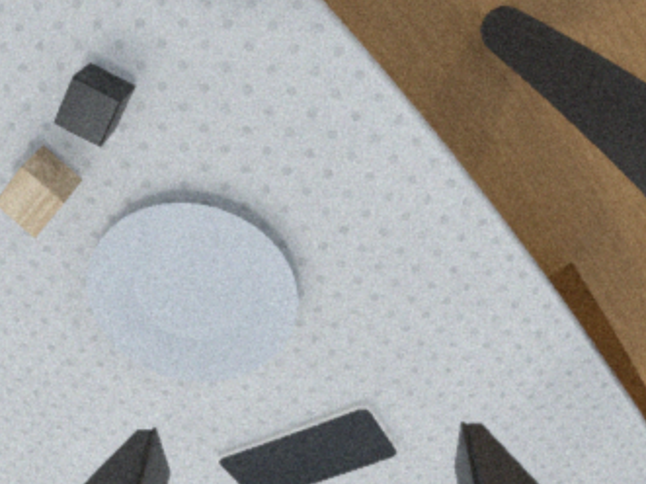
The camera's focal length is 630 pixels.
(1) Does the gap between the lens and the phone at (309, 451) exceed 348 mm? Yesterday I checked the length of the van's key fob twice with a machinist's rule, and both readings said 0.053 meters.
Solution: Yes.
